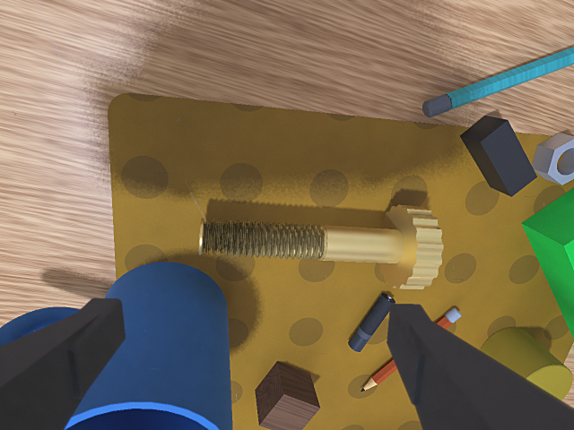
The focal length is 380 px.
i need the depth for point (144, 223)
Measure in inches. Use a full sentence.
Seen from the camera, point (144, 223) lies at a depth of 8.4 inches.
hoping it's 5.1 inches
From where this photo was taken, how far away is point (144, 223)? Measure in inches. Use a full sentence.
Measured from the camera, point (144, 223) is 8.4 inches away.
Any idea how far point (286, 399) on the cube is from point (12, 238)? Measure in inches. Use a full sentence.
The 3D distance between point (286, 399) on the cube and point (12, 238) comes to 7.2 inches.
